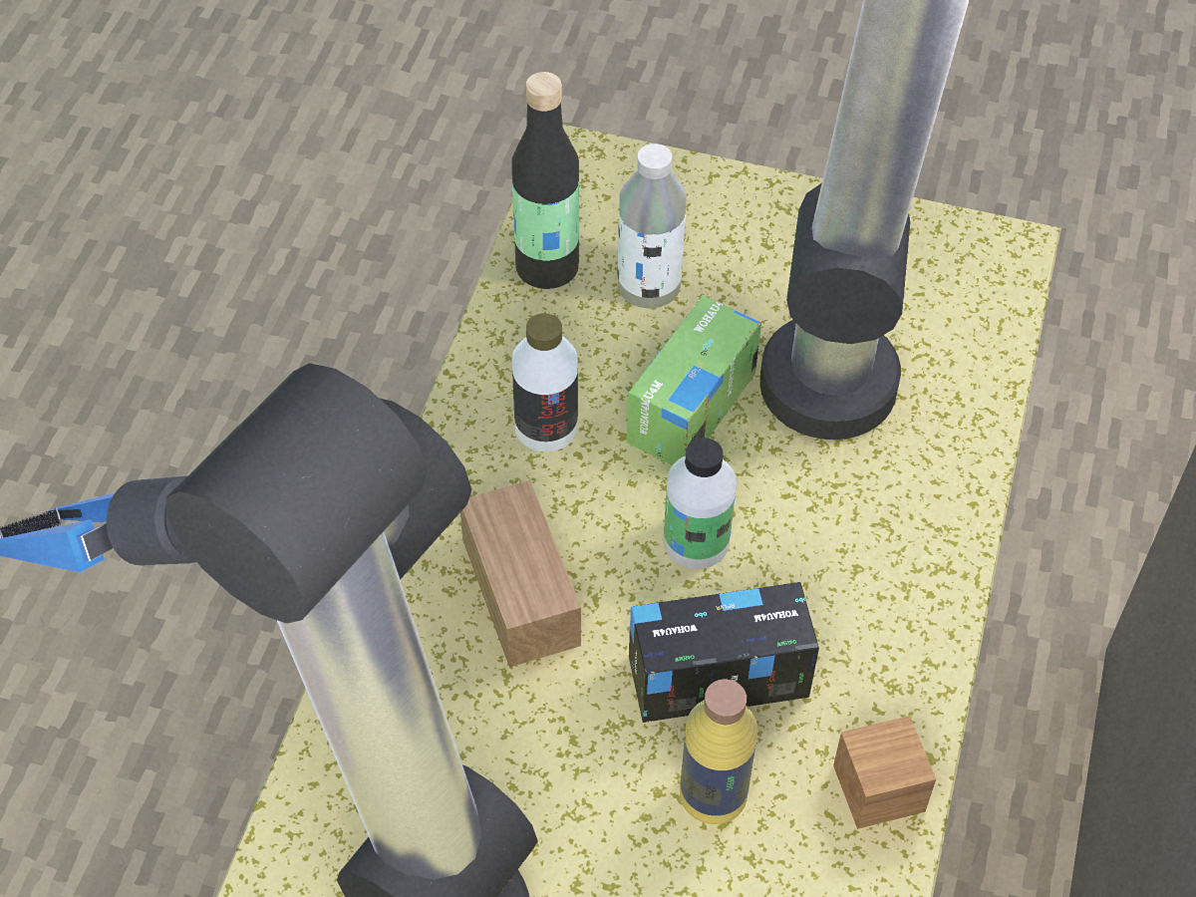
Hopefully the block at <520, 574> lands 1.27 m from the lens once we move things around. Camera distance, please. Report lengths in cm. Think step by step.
True size ≈ 6.9 cm
Opposite edges: (481, 587), (560, 558)
Size in pixels = sqrt((560 - 481)^2 + (587 - 558)^2) = 84 px
Focal length ≈ 1930 px
Depth = focal length * true size / size in pixels = 1930 * 6.9 / 84 = 158.5 cm
